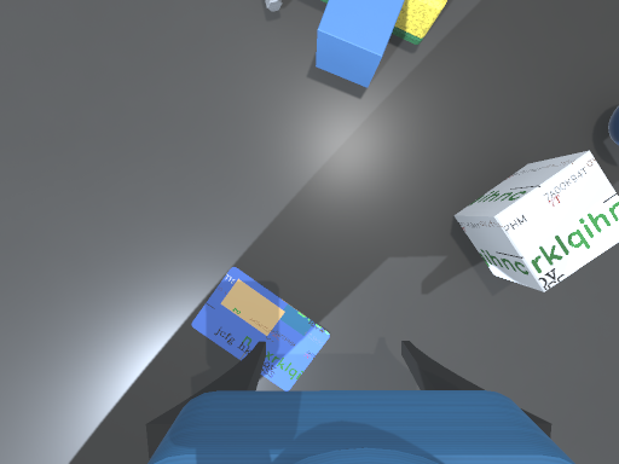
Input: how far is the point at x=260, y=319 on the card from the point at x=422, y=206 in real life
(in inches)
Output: 5.5 in
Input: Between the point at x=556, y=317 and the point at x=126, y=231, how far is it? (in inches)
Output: 12.3 in
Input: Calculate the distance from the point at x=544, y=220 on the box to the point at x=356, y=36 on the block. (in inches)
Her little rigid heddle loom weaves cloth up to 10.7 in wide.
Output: 5.6 in
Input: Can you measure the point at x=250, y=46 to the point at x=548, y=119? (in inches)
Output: 8.1 in
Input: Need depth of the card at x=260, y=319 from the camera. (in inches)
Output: 7.6 in
